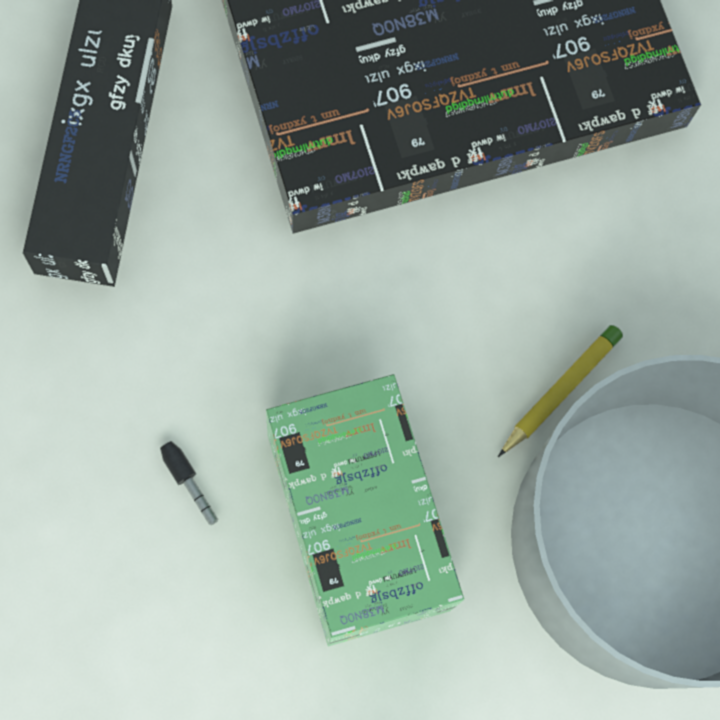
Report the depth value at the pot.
Around 32.2 inches
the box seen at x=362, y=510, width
Around 2.9 inches
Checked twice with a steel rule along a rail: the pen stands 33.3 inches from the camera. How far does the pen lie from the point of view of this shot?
33.3 inches
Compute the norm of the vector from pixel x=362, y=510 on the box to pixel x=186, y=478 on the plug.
Around 4.7 inches
